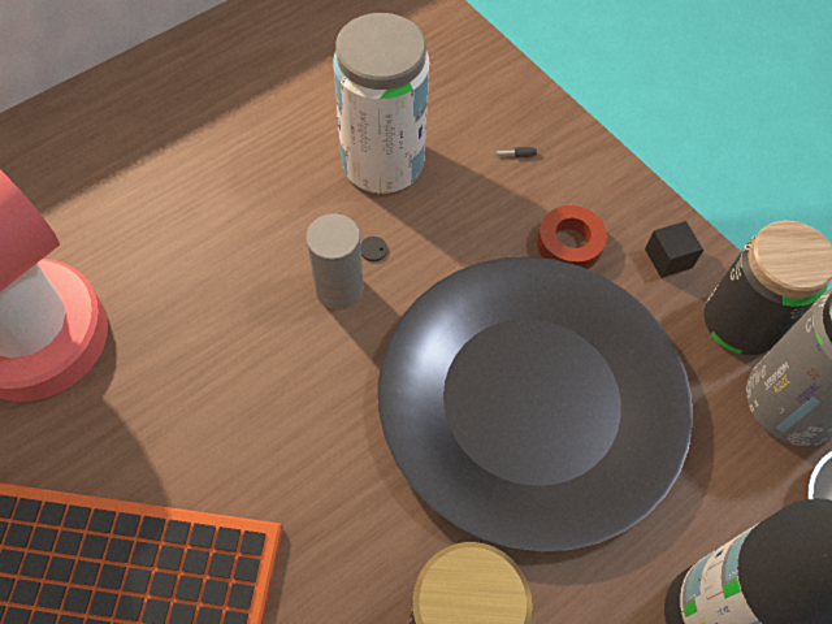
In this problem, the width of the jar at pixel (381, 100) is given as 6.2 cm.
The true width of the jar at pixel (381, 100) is 6.2 cm.
